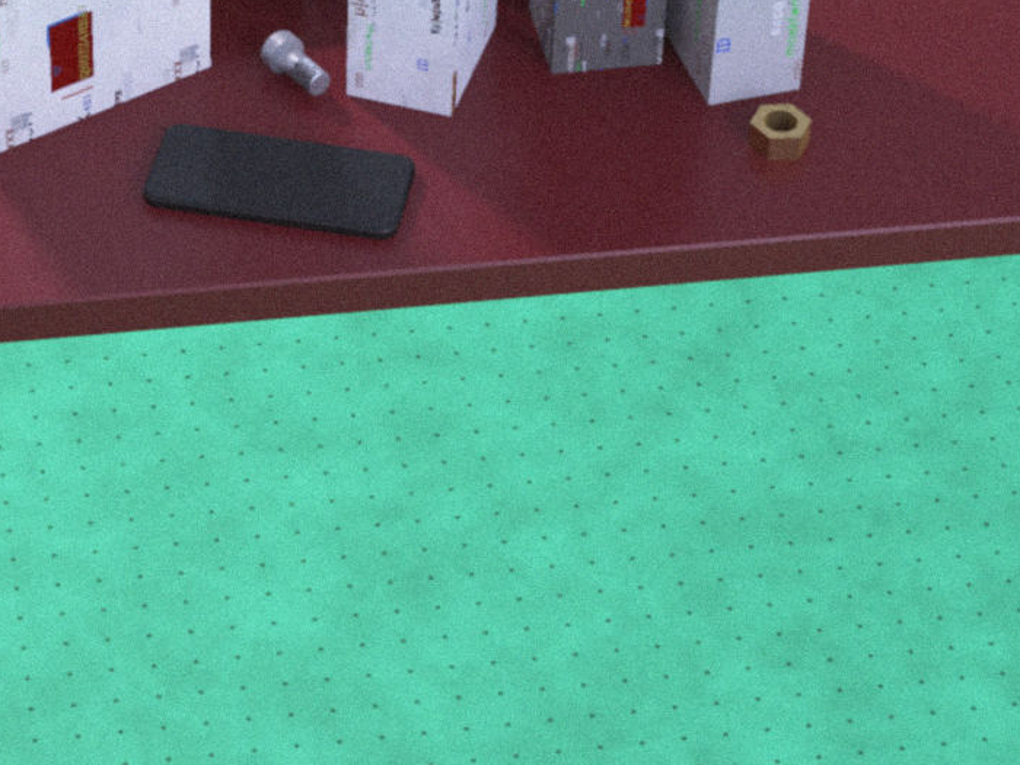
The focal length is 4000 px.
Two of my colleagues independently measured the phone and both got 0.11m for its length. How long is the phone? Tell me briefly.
From what you told me, 0.11m.

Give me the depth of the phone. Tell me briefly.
1.71m.

